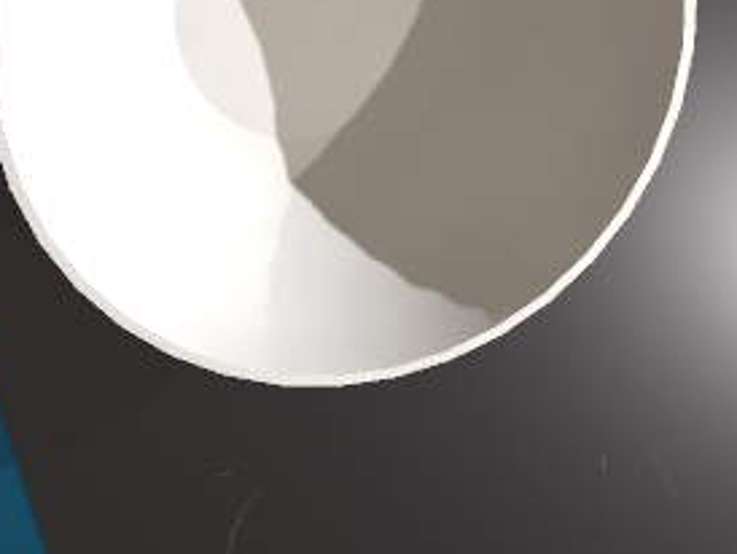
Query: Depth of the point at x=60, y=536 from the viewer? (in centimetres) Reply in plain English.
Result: The depth of the point at x=60, y=536 is 45 centimetres.
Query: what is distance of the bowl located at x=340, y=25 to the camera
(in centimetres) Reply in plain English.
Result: The z-distance from the camera to the bowl located at x=340, y=25 is 40 centimetres.
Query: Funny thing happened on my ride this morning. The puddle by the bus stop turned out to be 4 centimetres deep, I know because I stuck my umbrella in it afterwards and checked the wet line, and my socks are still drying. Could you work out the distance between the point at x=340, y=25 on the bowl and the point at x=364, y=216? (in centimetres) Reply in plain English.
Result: The vector from the point at x=340, y=25 on the bowl to the point at x=364, y=216 has a length of 5 centimetres.
